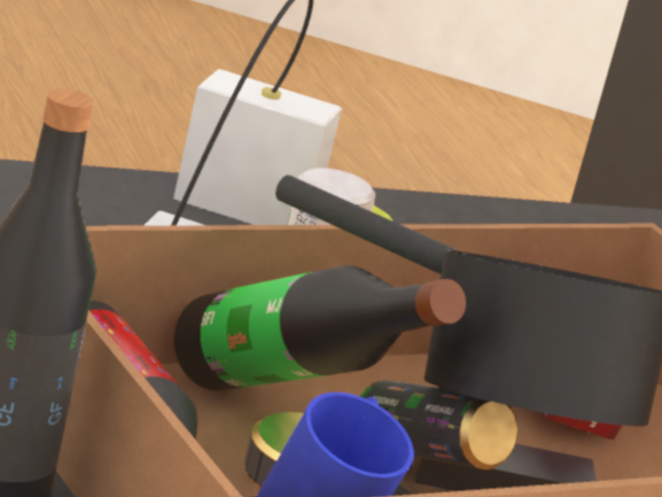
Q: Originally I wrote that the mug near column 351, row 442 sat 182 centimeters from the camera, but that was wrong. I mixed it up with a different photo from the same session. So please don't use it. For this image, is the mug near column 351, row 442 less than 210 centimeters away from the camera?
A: yes
